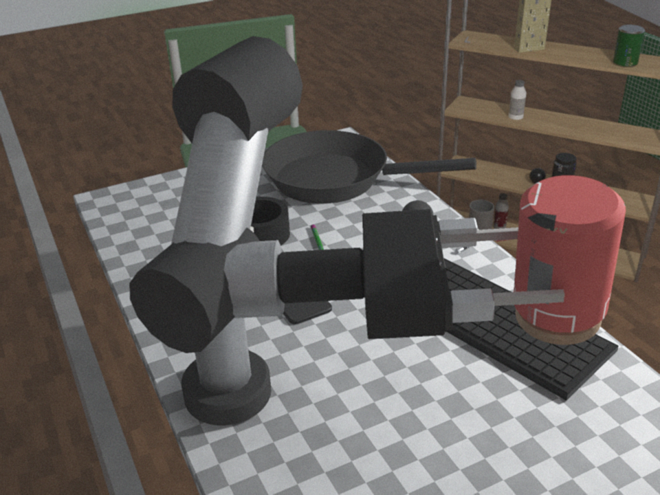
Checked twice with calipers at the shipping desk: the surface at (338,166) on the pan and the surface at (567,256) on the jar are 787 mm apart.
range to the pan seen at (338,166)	1267 mm
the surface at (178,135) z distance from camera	3138 mm
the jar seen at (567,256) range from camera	507 mm
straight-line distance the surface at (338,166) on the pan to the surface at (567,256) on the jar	787 mm
